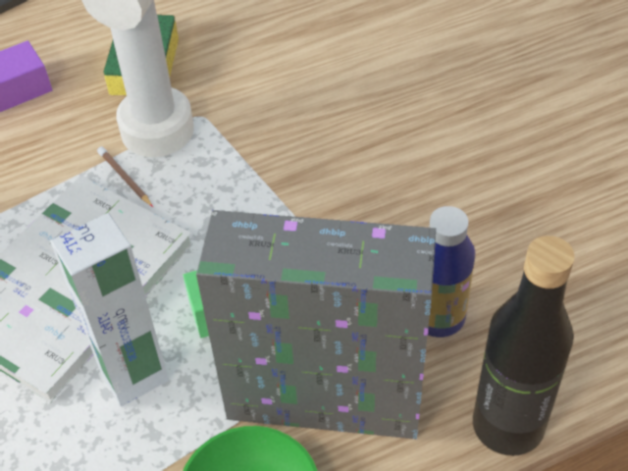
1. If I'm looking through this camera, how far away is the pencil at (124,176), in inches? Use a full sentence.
The camera is separated from the pencil at (124,176) by 39.9 inches.
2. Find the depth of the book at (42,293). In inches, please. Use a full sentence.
The depth of the book at (42,293) is 36.1 inches.
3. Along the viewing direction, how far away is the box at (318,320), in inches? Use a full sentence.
Seen from the camera, the box at (318,320) lies at a depth of 28 inches.
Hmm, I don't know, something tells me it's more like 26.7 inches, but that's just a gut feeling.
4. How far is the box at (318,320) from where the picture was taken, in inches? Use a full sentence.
Along the camera's viewing axis, the box at (318,320) is 28 inches out.
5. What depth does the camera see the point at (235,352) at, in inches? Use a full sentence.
Measured from the camera, the point at (235,352) is 30 inches away.
